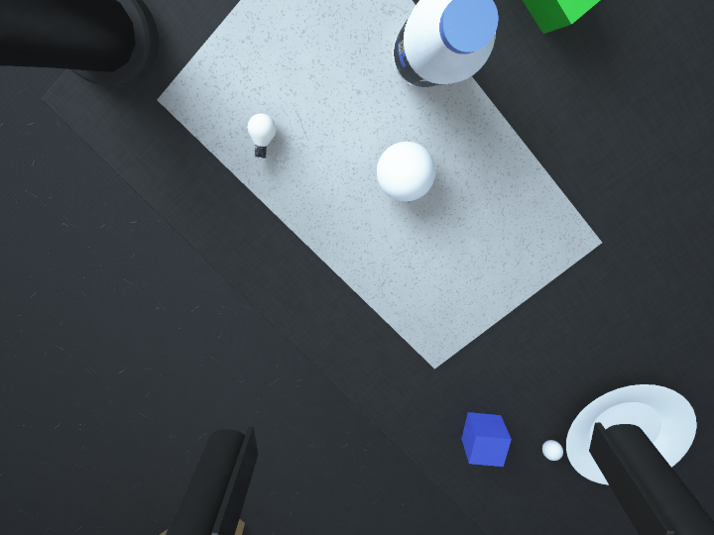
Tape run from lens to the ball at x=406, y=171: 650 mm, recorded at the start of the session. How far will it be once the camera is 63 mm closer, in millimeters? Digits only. 587
